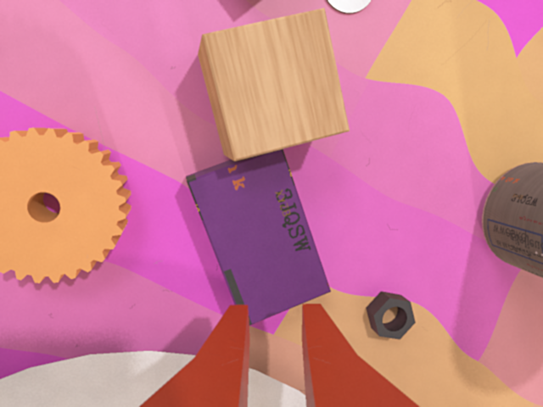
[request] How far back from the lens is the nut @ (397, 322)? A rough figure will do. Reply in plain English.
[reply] Around 0.23m.
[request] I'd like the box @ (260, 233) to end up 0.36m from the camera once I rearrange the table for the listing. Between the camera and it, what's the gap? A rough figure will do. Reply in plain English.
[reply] It's roughly 0.19m from the lens.
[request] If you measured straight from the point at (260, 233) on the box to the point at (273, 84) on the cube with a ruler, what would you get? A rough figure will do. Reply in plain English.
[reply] About 0.06m, straight-line.
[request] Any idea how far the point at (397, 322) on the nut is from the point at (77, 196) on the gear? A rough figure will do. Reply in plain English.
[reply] approx 0.16m
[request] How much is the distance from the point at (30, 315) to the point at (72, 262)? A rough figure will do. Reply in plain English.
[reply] Somewhere around 0.04m.
